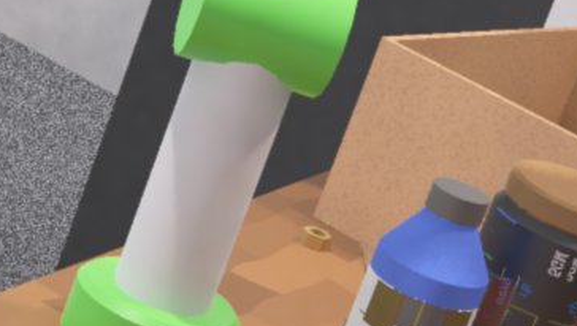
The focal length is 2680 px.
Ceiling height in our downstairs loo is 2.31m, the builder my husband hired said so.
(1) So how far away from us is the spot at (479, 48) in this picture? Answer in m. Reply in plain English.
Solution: Seen from the camera, the spot at (479, 48) lies at a depth of 1.71m.
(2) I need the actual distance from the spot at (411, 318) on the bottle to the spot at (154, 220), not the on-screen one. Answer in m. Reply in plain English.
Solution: Between the spot at (411, 318) on the bottle and the spot at (154, 220), the distance is 0.14m.
